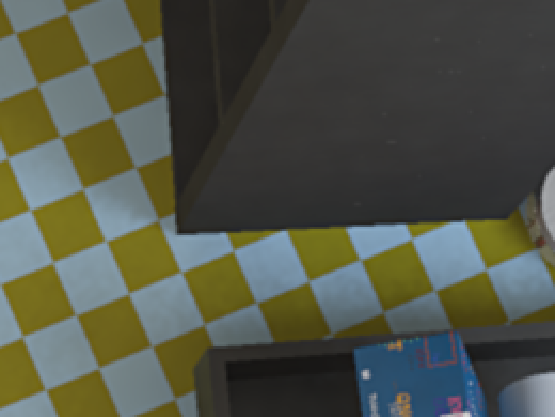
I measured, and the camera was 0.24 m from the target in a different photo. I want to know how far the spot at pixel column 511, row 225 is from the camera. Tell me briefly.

2.67 m from the camera.

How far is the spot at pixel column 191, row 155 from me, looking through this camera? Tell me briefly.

It's roughly 2.63 m from the lens.

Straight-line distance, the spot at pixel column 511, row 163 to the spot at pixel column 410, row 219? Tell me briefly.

That's roughly 0.16 m.

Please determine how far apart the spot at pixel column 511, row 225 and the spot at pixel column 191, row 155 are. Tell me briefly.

Just about 0.21 m.

